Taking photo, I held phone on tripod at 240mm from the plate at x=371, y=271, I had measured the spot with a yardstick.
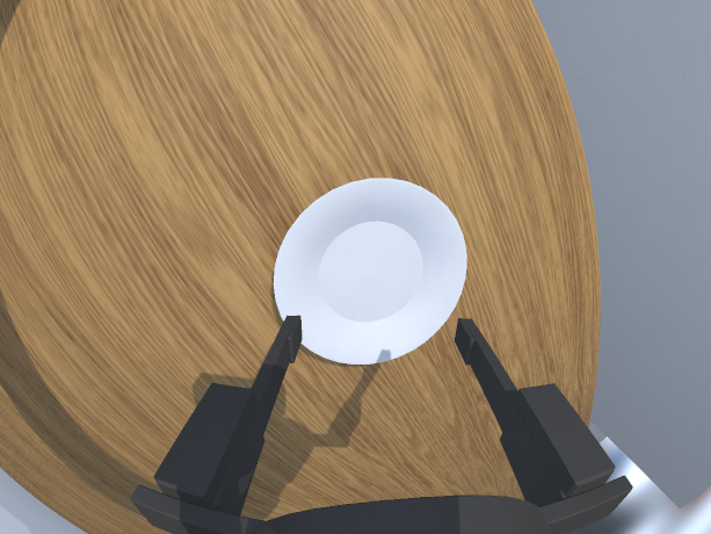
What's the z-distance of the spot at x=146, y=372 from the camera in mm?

About 232mm.

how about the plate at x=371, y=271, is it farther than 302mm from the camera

No.

